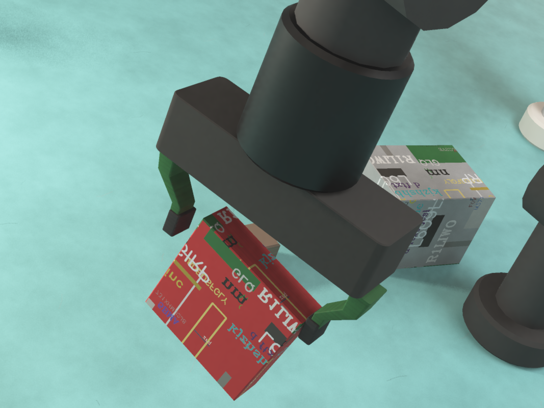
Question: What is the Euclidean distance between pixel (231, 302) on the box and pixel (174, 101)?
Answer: Approximately 129 millimeters.

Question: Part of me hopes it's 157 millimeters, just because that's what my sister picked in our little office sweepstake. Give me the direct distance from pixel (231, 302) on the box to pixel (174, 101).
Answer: Approximately 129 millimeters.

